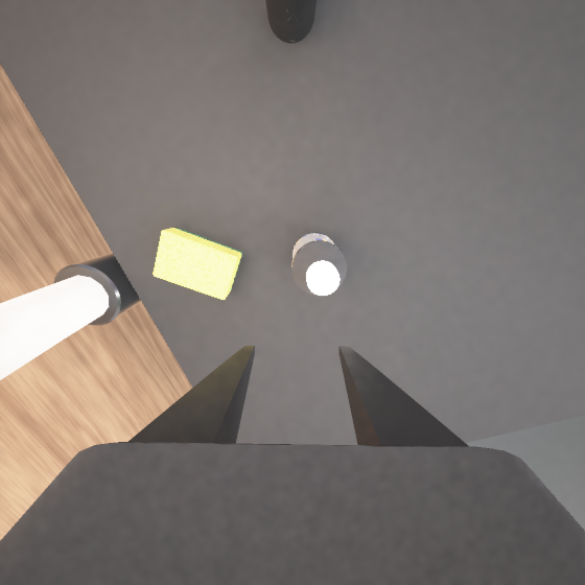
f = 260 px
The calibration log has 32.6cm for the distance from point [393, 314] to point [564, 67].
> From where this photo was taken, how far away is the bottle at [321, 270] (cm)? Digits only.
23
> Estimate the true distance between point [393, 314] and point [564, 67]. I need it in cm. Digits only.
32.6
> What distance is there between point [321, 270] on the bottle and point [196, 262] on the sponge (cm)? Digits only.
16.7
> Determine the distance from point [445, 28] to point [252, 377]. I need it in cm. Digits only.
49.1
